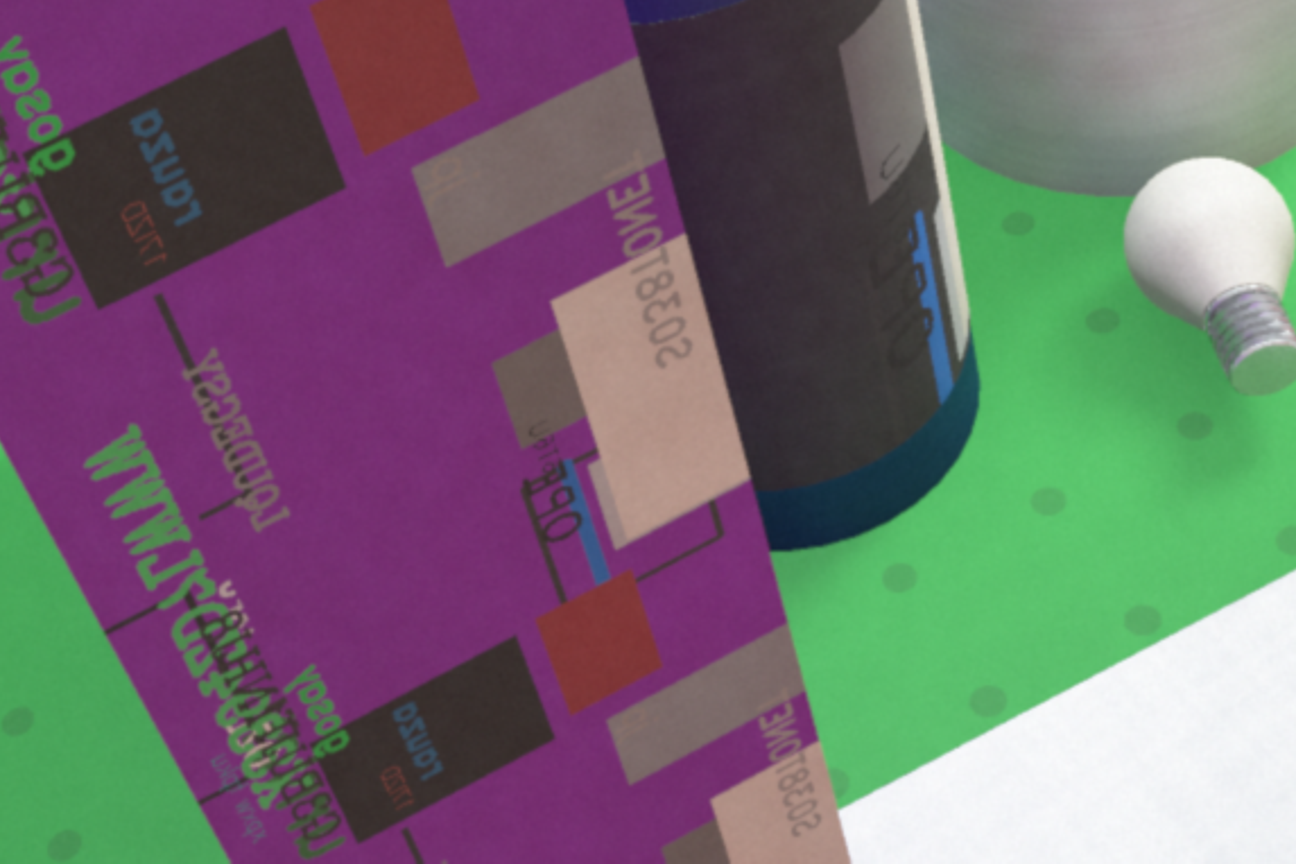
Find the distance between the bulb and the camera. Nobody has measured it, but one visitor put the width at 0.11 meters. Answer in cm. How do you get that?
Real size ≈ 2.2 cm
Opposite edges: (1181, 320), (1289, 217)
Apparent size = √((1289 − 1181)² + (320 − 217)²) = 149 px
Focal length ≈ 2860 px
Depth = focal length × real size ÷ apparent size = 2860 × 2.2 ÷ 149 = 42.2 cm
